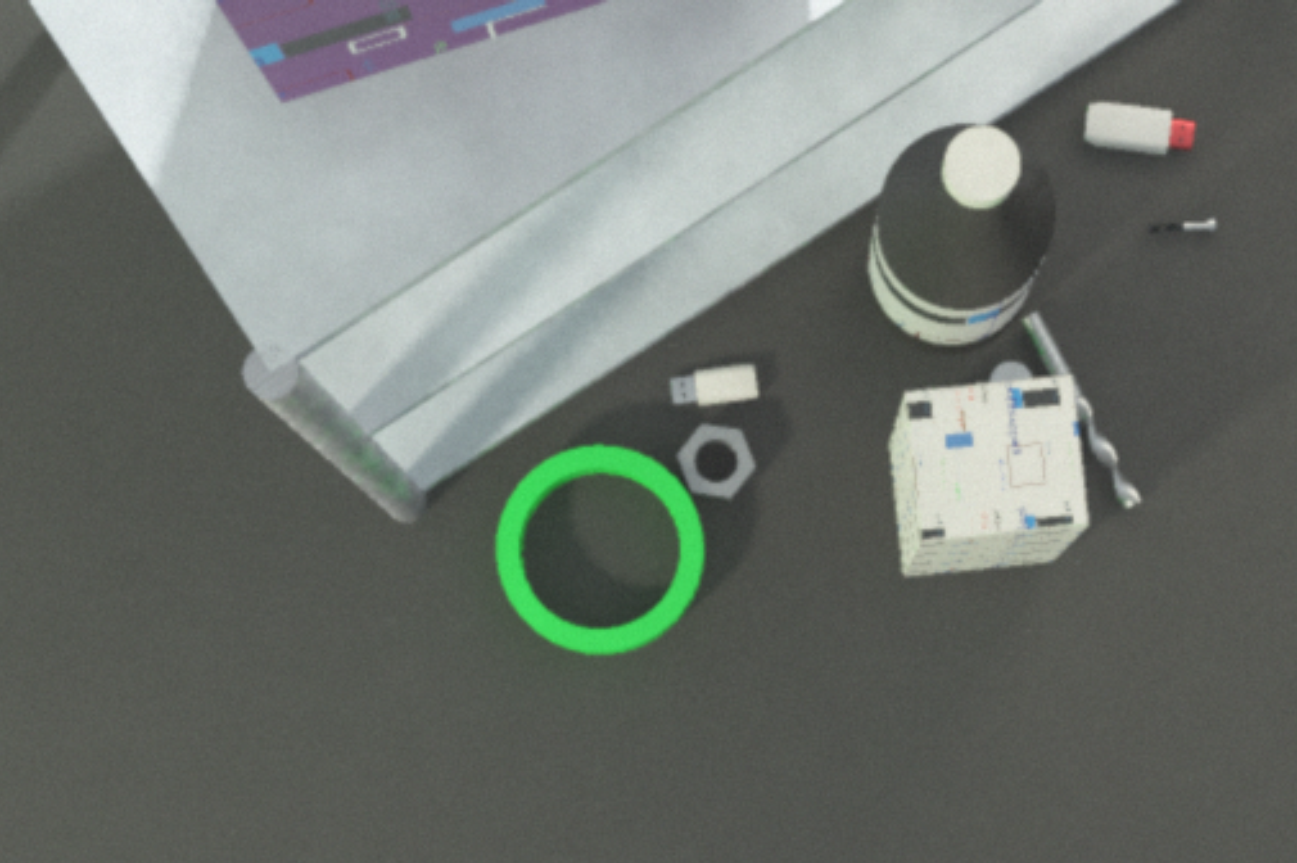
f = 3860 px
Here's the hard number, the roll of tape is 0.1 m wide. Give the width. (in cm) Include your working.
Actual size ~ 10.0 cm (your figure)
Answer: 10.0 cm
